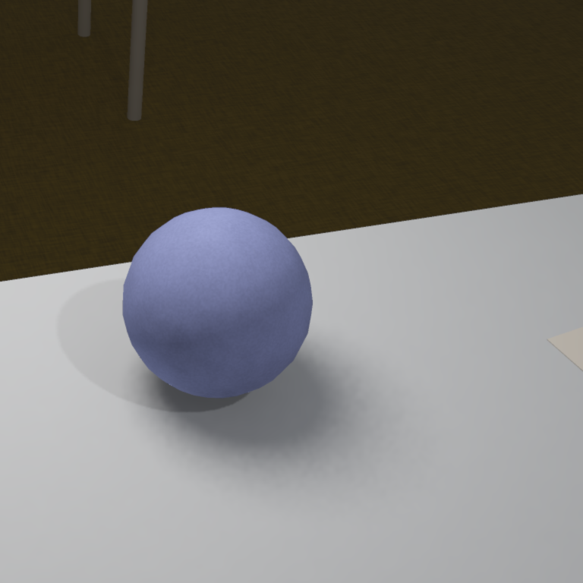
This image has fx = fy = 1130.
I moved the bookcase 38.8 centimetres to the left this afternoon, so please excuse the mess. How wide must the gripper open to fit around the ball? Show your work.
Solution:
Depth ≈ 32.7 cm
Edge pixels: (123, 302), (312, 302)
Span in the image = 312 − 123 = 189 px
Physical span = depth × span in the image ÷ focal length = 32.7 × 189 ÷ 1130 = 5.5 cm
